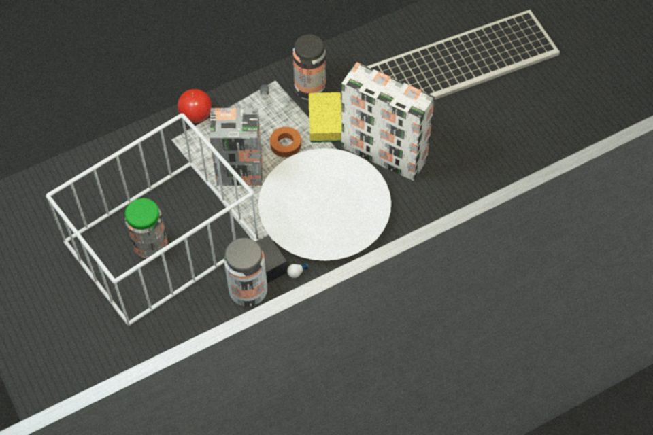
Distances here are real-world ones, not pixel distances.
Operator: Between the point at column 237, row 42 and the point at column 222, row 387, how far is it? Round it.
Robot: 182 cm
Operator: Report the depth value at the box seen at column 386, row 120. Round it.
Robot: 219 cm
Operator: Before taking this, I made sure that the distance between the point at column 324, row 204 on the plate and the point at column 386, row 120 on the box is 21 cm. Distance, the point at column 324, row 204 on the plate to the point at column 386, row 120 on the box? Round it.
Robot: 21 cm
